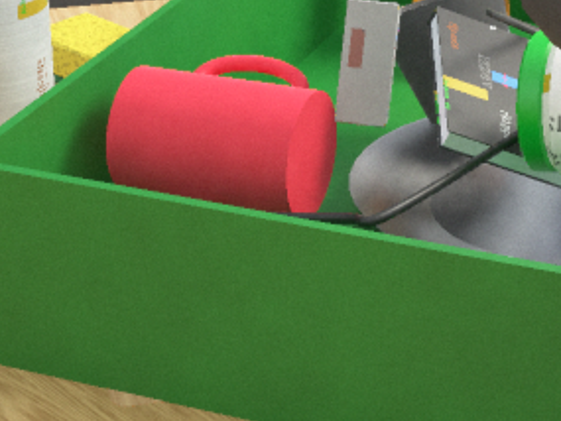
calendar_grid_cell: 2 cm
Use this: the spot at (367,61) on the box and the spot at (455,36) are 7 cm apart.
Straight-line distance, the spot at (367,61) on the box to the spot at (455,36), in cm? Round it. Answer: 7
